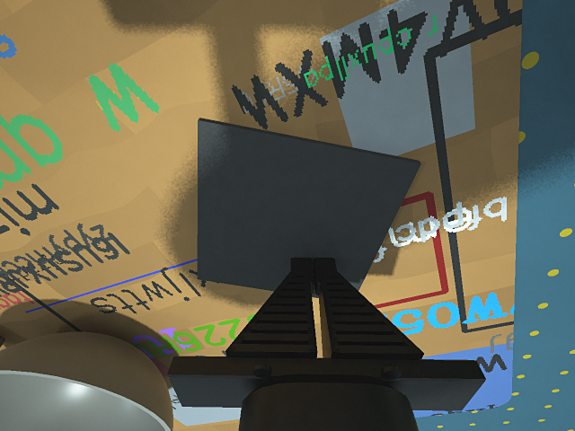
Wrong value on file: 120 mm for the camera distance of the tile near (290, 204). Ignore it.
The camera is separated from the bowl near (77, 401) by 193 mm.
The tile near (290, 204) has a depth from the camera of 110 mm.
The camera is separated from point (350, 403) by 66 mm.
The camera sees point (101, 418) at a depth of 195 mm.
